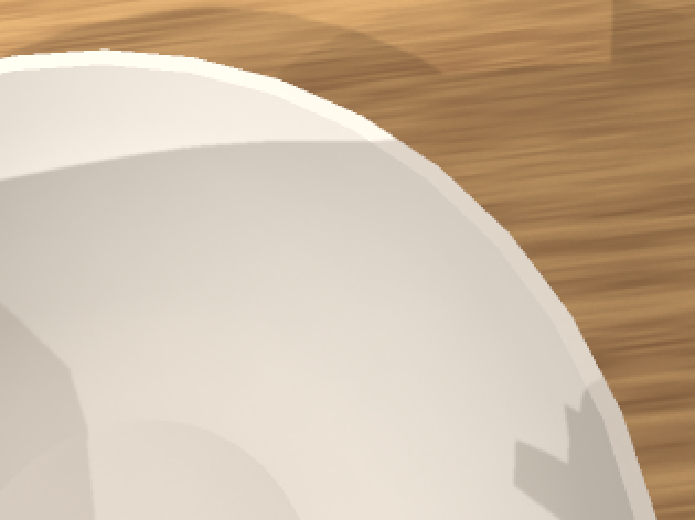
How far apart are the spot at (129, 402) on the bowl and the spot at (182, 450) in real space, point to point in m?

0.016 meters

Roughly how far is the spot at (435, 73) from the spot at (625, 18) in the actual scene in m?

0.05 meters

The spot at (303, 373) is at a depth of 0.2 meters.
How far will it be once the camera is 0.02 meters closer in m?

0.18 meters

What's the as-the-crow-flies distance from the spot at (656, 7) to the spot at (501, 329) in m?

0.114 meters

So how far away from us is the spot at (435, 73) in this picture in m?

0.232 meters

